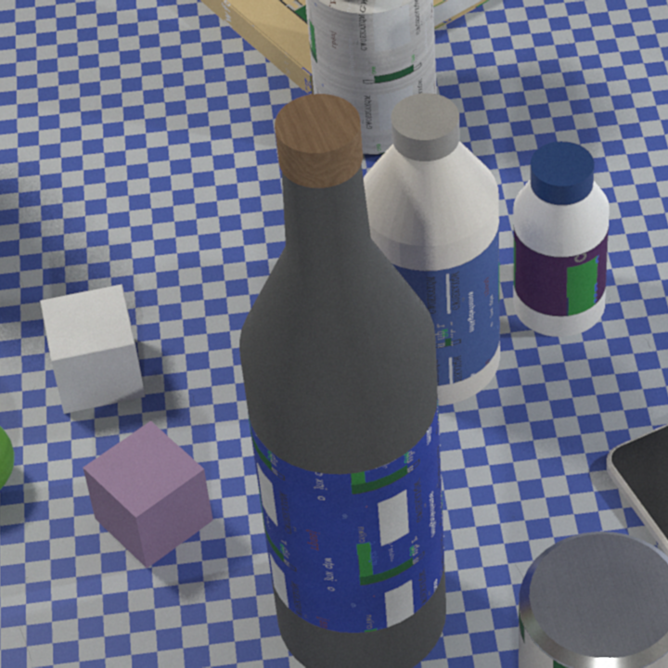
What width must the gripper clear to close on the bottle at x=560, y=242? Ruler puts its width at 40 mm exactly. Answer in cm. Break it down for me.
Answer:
Real size ≈ 4.0 cm (as stated)
No estimate is needed, so the answer is 4.0 cm.
